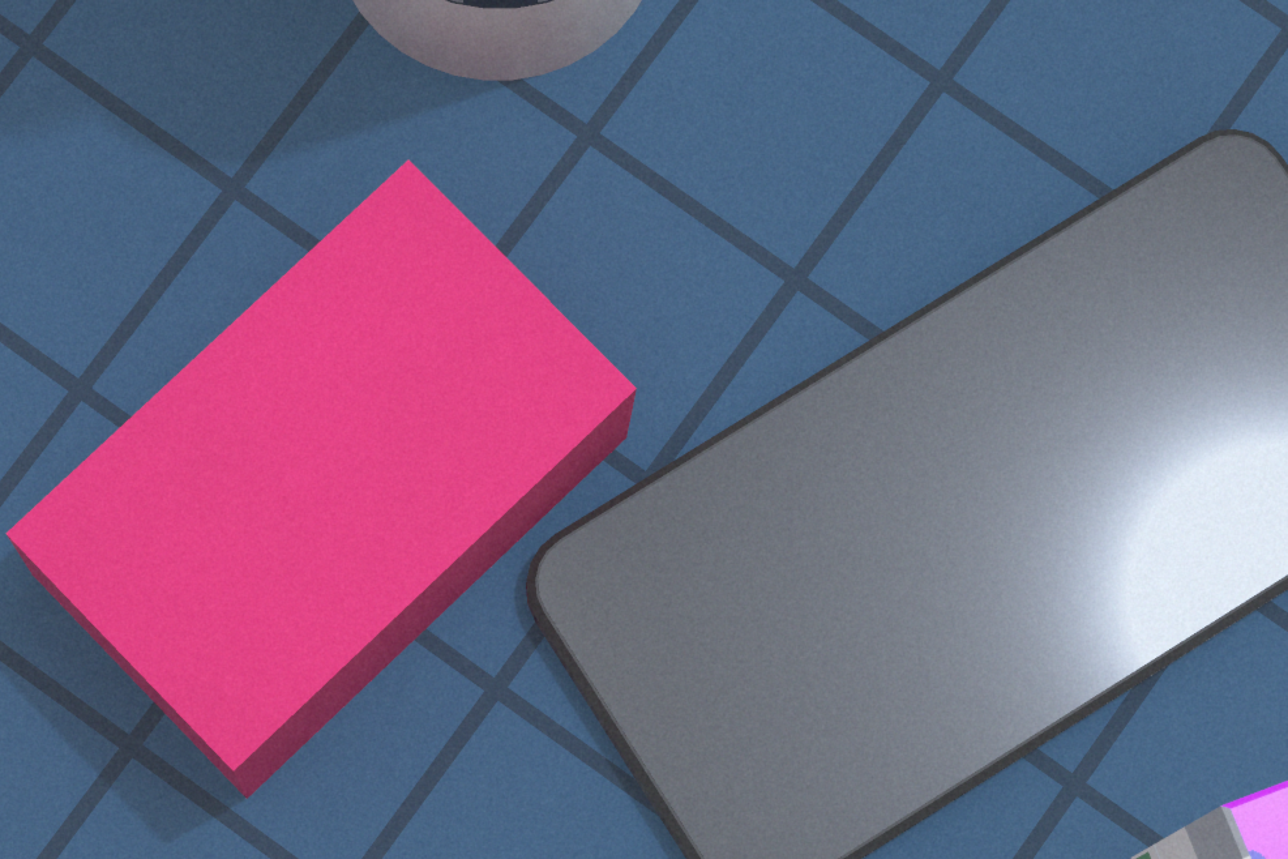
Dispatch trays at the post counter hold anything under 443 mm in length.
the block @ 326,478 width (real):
61 mm
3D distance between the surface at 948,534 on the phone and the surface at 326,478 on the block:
110 mm
